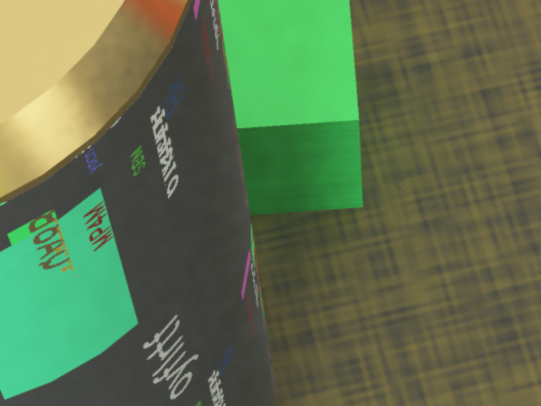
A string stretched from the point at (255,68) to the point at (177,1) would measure 4.2 in.
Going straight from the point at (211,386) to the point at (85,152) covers 2.6 in.
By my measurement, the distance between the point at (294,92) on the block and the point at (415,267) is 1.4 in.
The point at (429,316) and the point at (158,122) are 4.8 in apart.
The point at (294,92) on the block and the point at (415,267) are 1.4 in apart.
